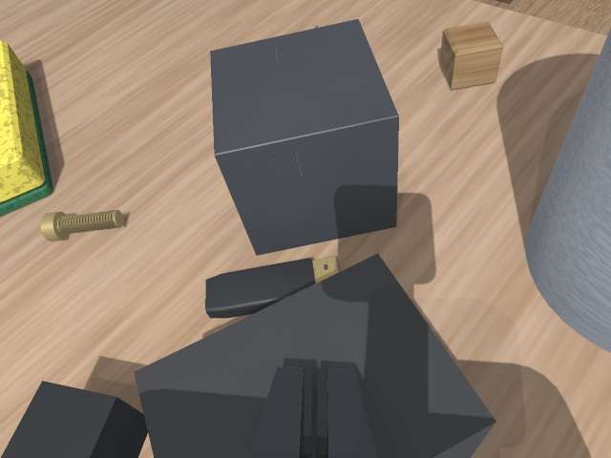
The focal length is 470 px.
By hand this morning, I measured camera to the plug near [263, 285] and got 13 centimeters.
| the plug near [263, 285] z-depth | 13 centimeters |
